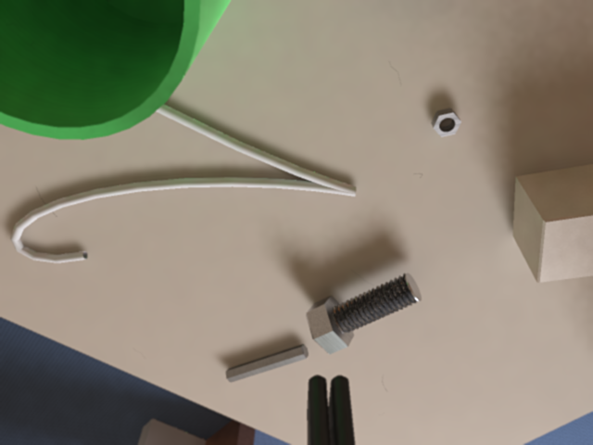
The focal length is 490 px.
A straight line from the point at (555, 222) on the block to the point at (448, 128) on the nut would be 0.055 m long.
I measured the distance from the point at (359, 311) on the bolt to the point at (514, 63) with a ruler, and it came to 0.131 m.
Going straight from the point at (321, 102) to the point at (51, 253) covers 0.16 m.
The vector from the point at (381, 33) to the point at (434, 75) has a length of 0.027 m.
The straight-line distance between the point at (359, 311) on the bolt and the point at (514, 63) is 0.131 m.
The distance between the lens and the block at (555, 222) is 0.188 m.
